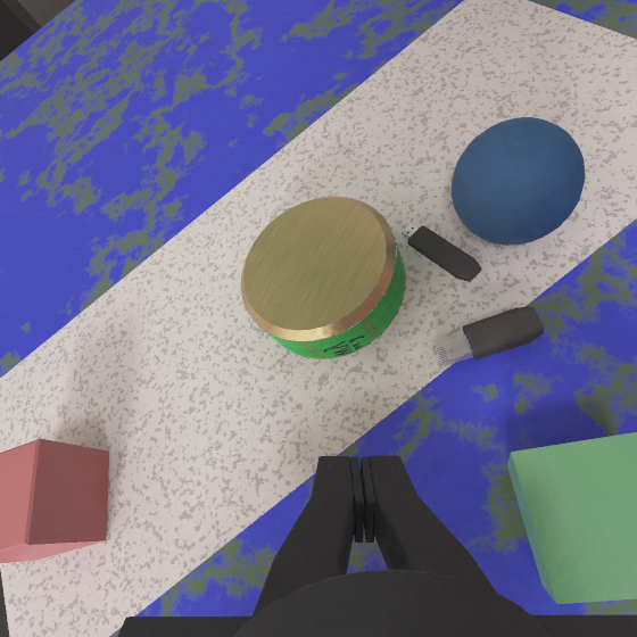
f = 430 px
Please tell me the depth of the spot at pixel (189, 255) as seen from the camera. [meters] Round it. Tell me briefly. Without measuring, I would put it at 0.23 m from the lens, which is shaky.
Looks like 0.3 m.
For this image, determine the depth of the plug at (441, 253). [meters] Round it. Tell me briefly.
Somewhere near 0.23 m.
